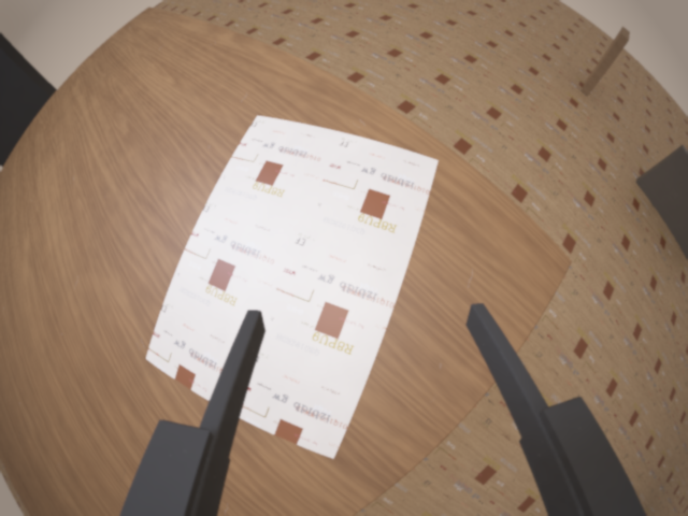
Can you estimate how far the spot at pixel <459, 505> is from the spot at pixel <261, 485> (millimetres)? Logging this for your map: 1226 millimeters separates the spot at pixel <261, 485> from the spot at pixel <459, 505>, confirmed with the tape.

1226 millimeters

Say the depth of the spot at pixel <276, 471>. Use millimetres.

203 millimeters

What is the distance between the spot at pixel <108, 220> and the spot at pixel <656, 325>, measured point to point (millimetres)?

2300 millimeters

